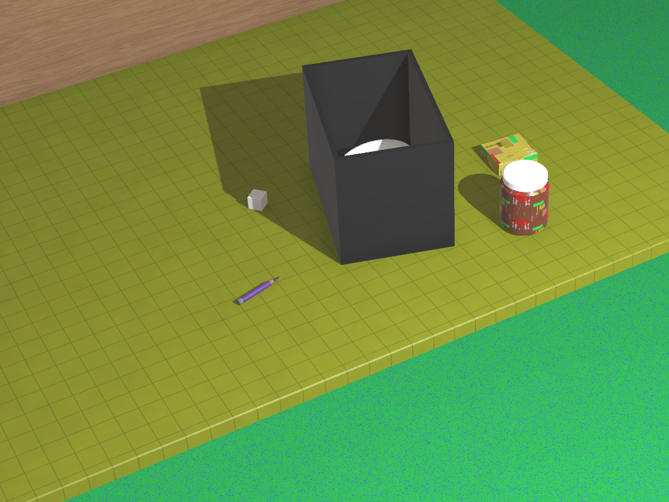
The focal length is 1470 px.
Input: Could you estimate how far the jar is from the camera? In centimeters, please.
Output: Its depth is about 250 cm.
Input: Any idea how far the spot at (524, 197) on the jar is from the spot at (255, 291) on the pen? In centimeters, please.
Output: Estimated: 48 cm.
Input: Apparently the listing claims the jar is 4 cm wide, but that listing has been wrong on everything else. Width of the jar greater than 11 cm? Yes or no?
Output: No
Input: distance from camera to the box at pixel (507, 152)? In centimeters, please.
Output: I'd estimate 271 cm.
